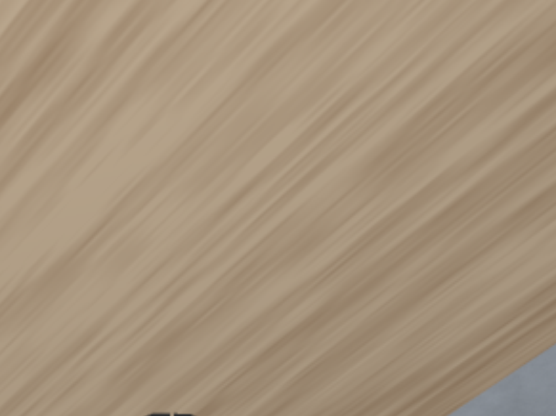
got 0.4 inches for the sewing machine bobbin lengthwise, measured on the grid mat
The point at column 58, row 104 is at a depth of 12.4 inches.
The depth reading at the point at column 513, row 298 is 16 inches.
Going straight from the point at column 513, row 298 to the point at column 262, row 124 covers 6.9 inches.
